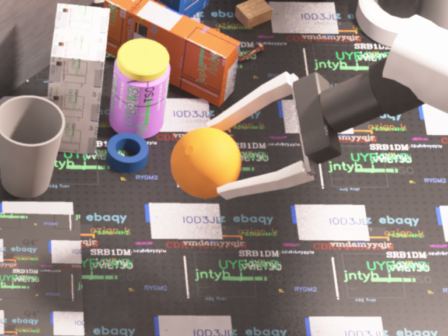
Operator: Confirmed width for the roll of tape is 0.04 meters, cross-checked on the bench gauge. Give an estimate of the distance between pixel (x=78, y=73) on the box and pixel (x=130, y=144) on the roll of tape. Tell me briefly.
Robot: I get 0.12 meters.
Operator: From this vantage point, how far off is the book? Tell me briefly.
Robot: It's 2.68 meters away.
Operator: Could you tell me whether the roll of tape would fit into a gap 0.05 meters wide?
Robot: Yes.
